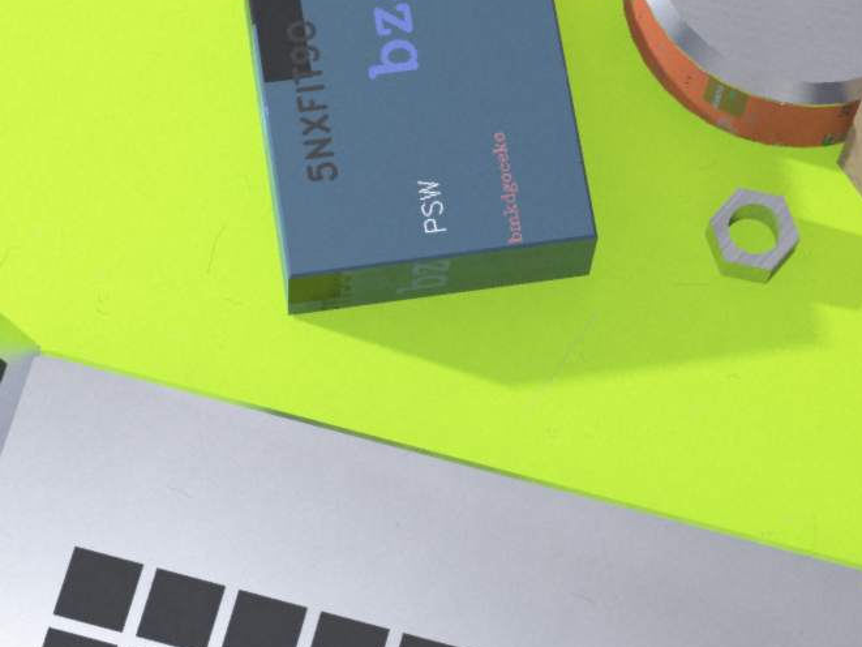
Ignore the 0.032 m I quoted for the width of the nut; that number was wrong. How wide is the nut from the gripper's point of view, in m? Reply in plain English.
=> I'd put it at 0.024 m.
